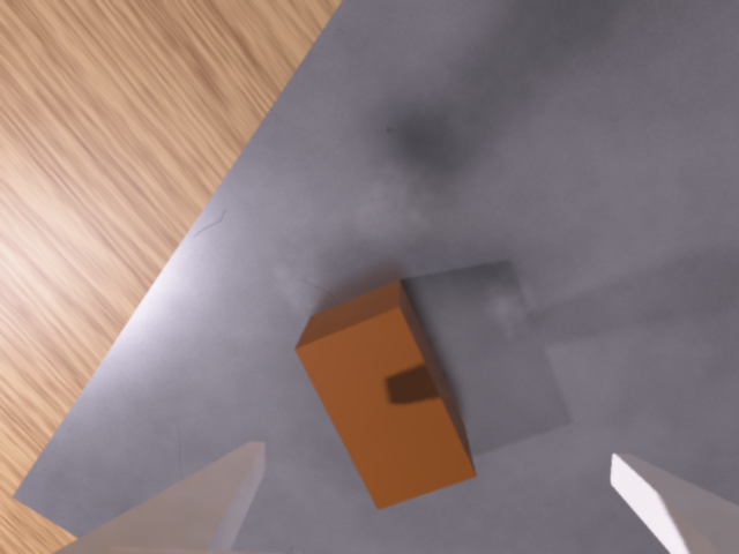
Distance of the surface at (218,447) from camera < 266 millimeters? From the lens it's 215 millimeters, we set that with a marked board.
Yep.
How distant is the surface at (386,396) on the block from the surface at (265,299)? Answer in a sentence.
The 3D distance between the surface at (386,396) on the block and the surface at (265,299) comes to 61 millimeters.
